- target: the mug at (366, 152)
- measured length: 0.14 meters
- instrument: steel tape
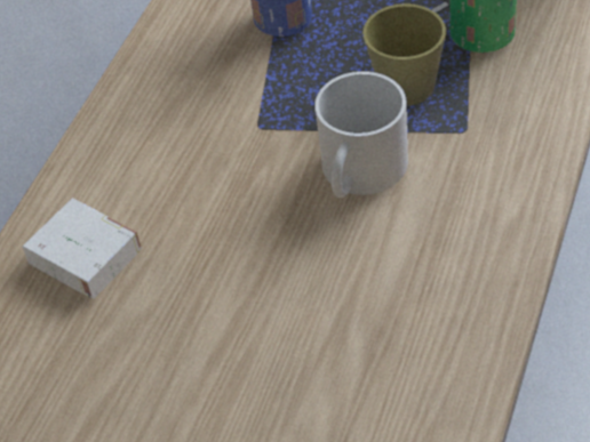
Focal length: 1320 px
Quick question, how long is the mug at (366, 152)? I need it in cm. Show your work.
Physical span = 14.0 cm (from the question)
There's nothing to calculate: the length is 14.0 cm.
